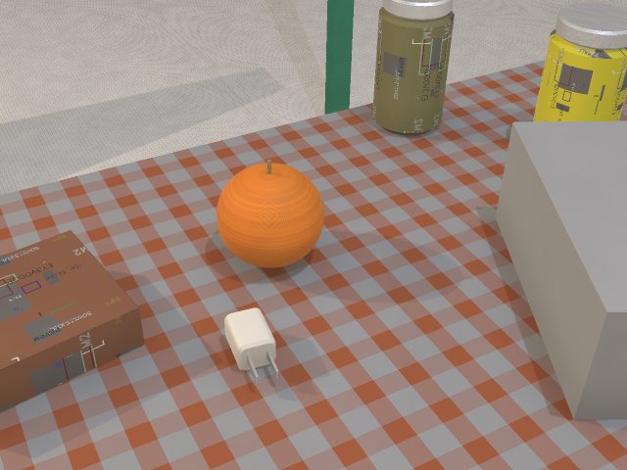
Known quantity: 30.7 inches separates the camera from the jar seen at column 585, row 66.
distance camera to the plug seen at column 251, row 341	23.9 inches.
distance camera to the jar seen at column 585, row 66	30.7 inches.
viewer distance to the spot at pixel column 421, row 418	23 inches.
